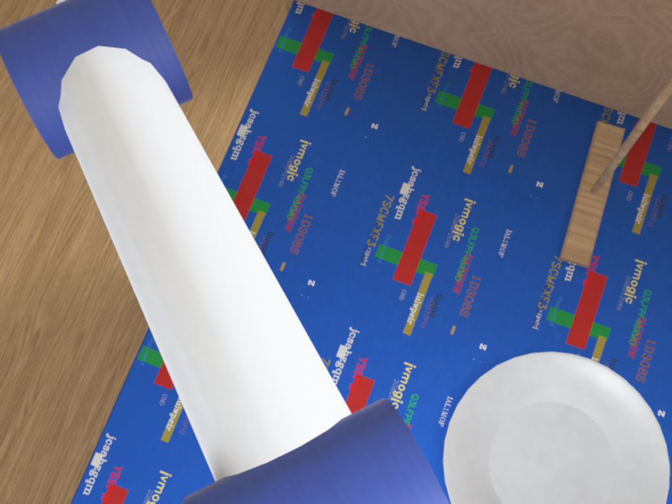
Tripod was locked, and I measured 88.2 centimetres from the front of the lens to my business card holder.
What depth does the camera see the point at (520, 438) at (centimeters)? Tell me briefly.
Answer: It's roughly 98.6 centimetres from the lens.
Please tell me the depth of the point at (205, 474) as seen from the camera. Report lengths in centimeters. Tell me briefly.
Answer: The depth is 98.2 centimetres.
